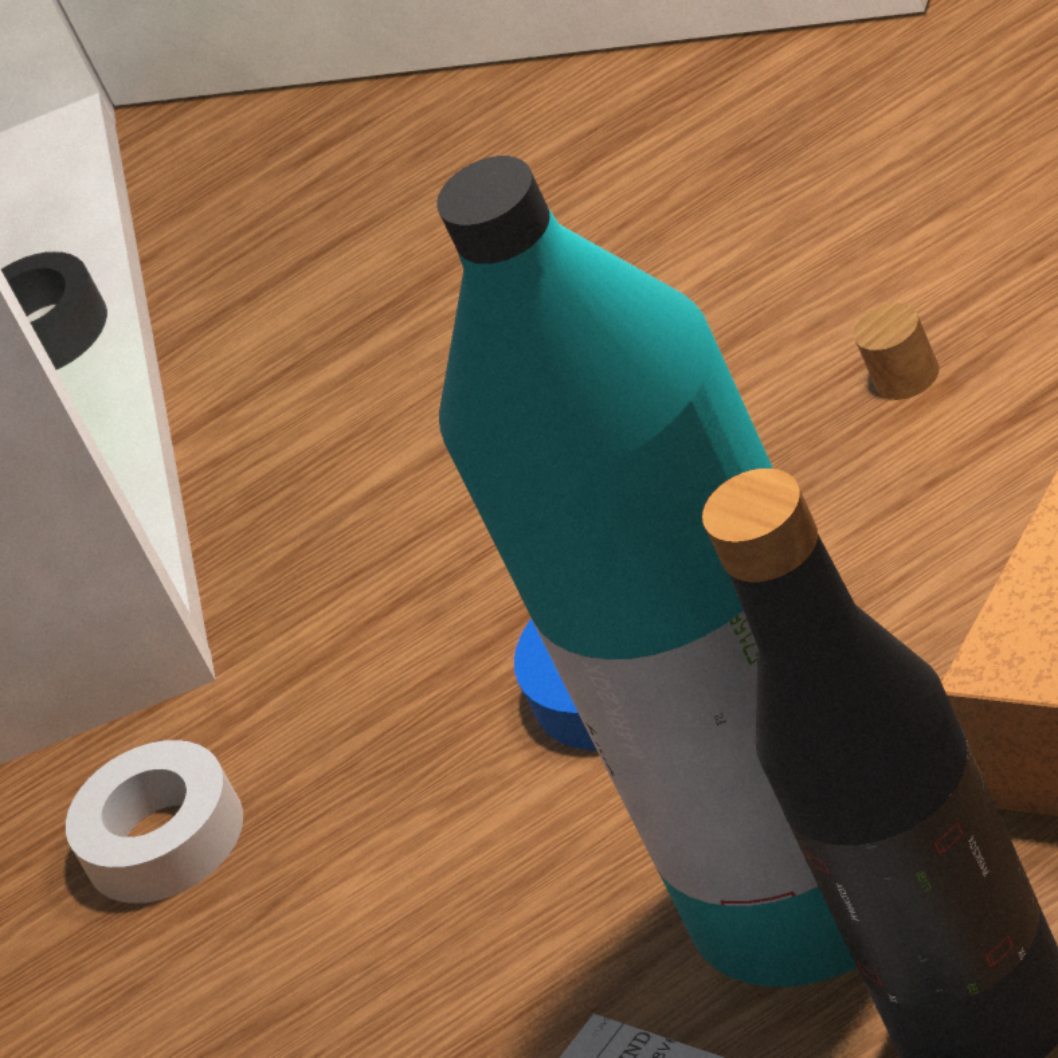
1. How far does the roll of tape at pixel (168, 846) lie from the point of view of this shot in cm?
206 cm
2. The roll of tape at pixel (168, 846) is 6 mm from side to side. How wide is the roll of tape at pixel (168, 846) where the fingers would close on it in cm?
It looks closer to 6 cm, so I'd double-check that 6 mm.
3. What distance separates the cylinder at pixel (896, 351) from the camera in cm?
211 cm
